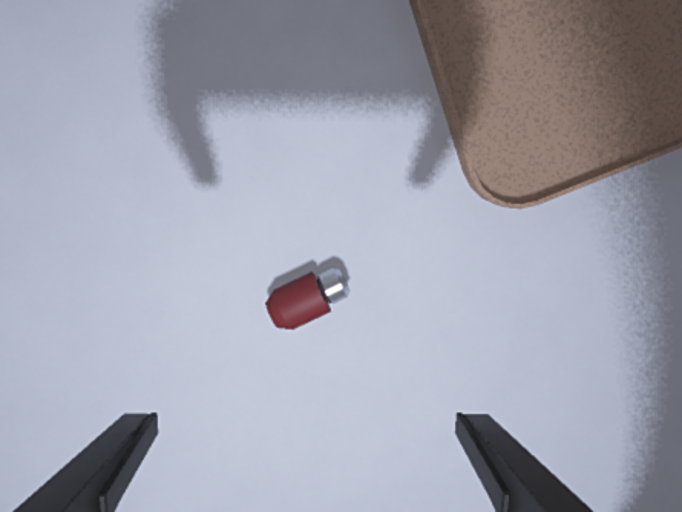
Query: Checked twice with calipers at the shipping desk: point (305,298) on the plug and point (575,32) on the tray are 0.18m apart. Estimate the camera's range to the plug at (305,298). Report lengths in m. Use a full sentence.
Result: Relative to the camera, the plug at (305,298) sits at a depth of 0.24m.
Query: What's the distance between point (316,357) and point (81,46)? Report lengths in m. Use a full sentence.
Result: The straight-line distance between point (316,357) and point (81,46) is 0.19m.
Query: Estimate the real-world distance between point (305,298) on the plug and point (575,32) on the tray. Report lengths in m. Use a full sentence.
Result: The distance from point (305,298) on the plug to point (575,32) on the tray is 0.18m.
